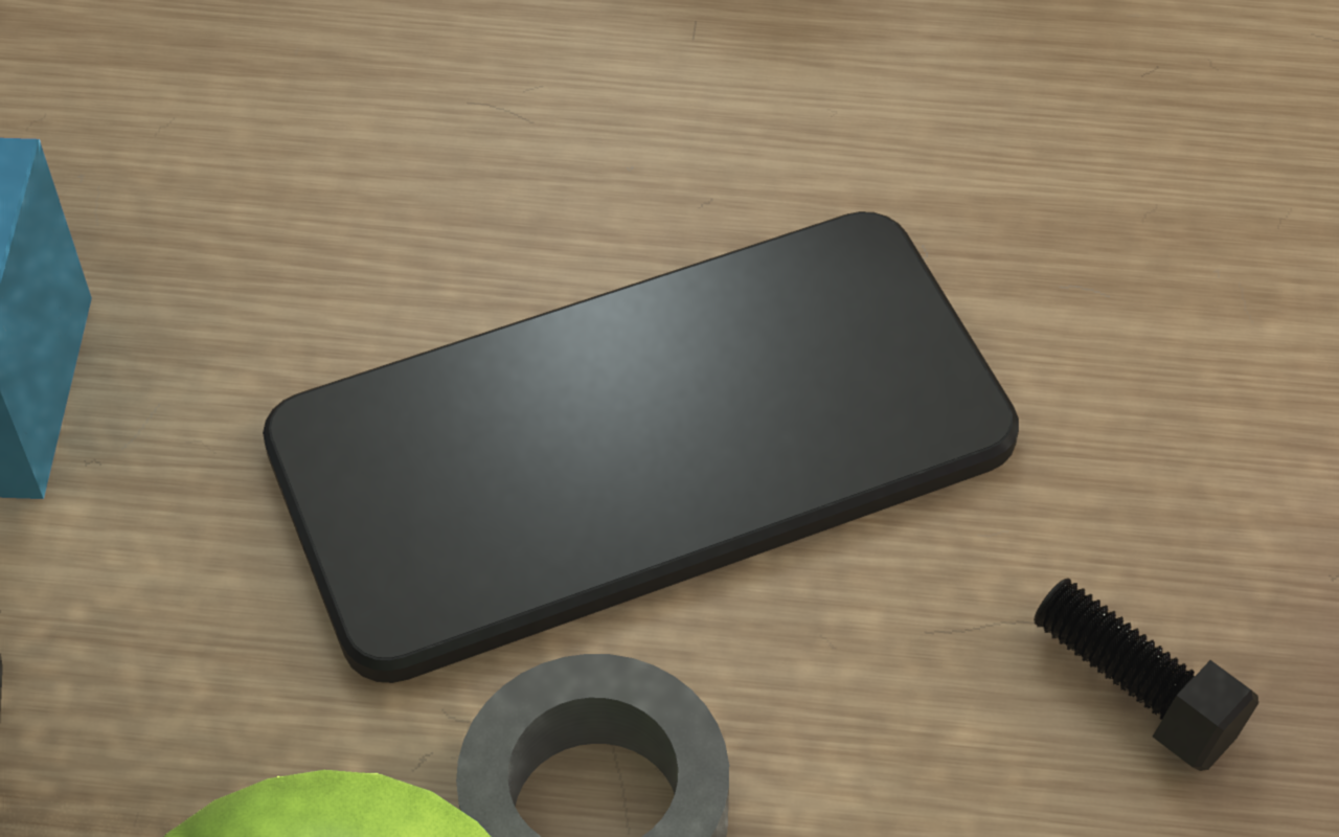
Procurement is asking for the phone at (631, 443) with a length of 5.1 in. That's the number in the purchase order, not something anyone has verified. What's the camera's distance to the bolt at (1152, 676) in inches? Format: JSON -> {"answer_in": 18.1}
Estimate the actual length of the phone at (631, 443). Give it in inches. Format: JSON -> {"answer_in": 5.9}
